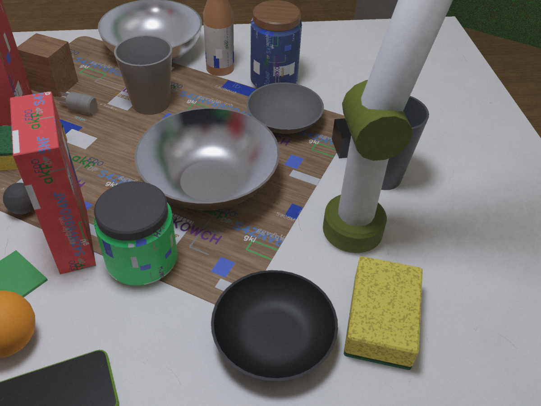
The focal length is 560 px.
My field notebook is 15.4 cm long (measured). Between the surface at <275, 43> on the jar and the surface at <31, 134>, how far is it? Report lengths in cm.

42.1 cm

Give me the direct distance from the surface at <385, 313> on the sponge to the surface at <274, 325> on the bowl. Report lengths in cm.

12 cm

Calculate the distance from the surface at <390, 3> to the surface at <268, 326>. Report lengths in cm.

214.4 cm

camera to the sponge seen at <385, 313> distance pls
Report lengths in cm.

59.1 cm

